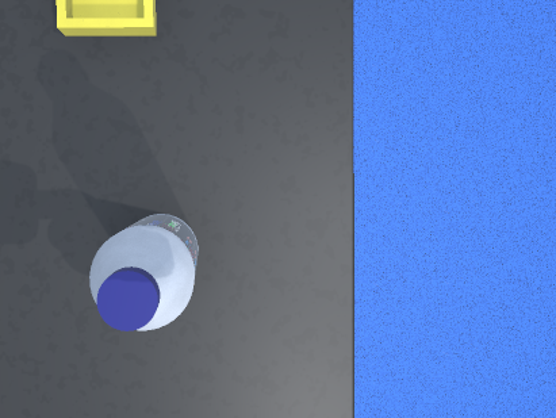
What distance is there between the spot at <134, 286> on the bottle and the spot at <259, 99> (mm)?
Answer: 247
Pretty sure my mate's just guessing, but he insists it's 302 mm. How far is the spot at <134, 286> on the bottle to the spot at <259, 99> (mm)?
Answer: 247
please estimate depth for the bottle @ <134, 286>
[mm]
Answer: 267
